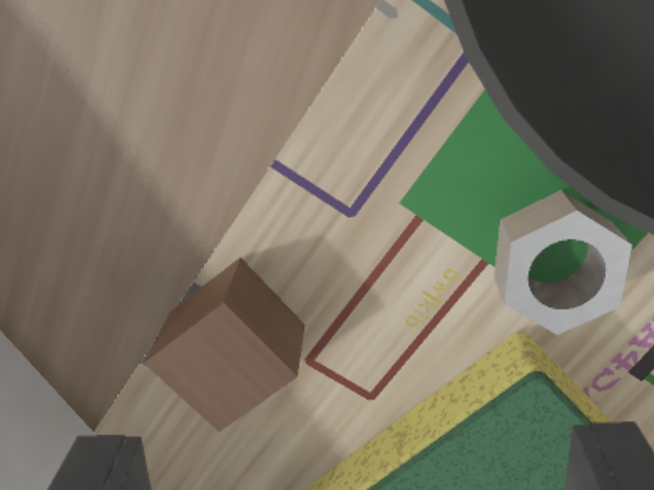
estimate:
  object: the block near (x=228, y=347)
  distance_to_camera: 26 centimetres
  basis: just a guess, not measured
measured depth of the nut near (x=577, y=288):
20 centimetres
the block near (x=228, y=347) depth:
19 centimetres
